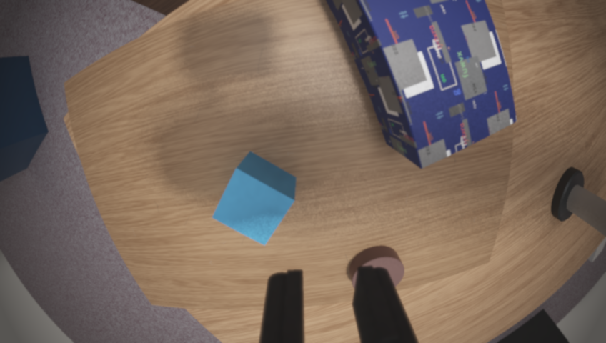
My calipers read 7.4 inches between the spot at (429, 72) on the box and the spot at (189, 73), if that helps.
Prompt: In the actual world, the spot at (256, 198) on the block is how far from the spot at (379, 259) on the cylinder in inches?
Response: 5.5 inches

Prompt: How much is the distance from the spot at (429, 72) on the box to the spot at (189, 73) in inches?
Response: 7.4 inches

